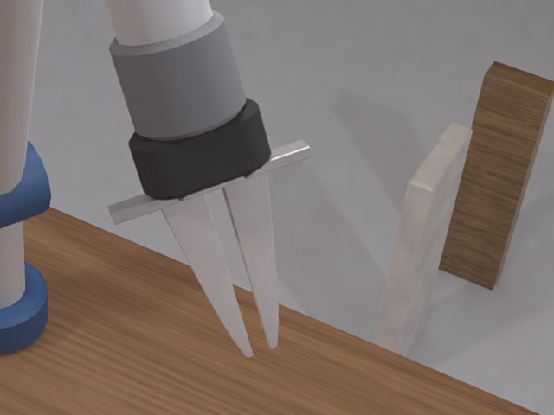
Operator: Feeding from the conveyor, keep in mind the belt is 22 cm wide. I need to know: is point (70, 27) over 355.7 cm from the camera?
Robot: nope
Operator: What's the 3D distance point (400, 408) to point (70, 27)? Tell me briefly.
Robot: A straight line from point (400, 408) to point (70, 27) would be 191.8 cm long.
